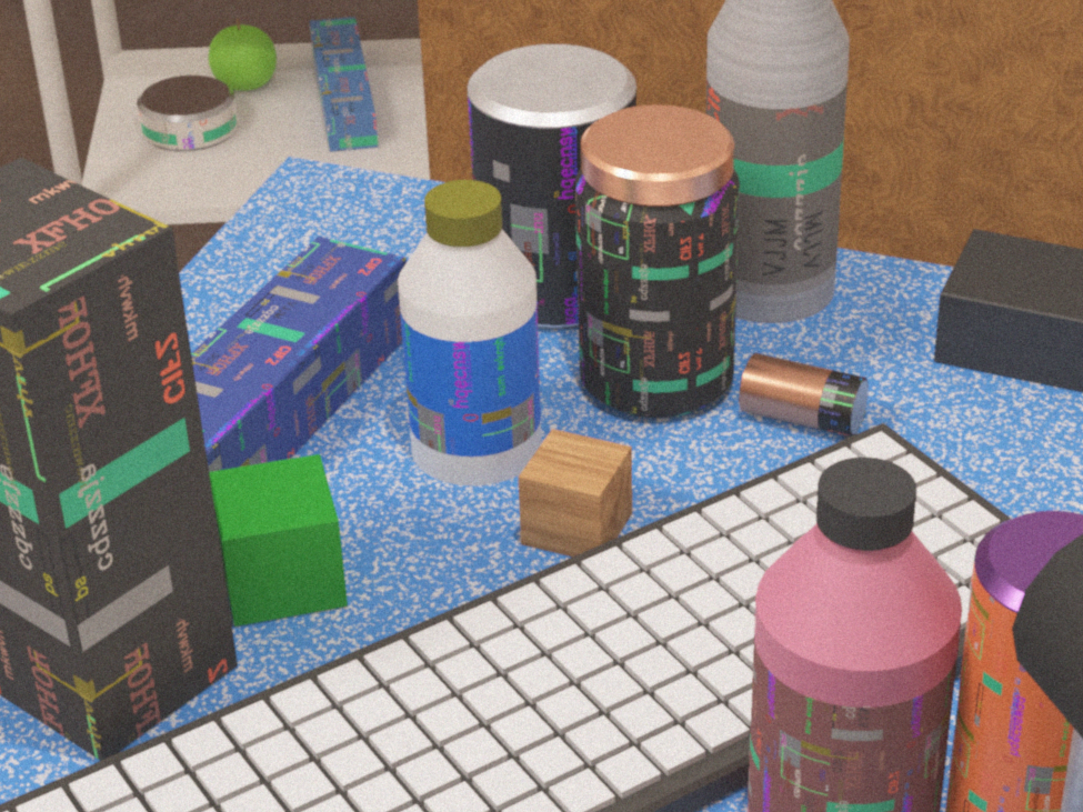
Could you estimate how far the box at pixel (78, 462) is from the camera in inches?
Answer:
28.3
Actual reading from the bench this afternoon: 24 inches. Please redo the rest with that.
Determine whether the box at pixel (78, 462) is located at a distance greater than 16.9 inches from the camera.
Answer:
Yep.
